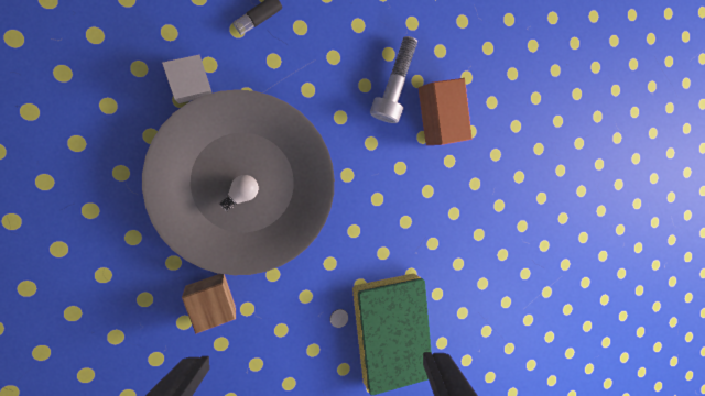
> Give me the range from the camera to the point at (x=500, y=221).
49.1 cm
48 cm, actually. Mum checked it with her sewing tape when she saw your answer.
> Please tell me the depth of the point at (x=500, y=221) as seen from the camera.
48 cm
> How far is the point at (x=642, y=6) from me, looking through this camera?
50.8 cm
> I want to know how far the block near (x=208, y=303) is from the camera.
36.2 cm
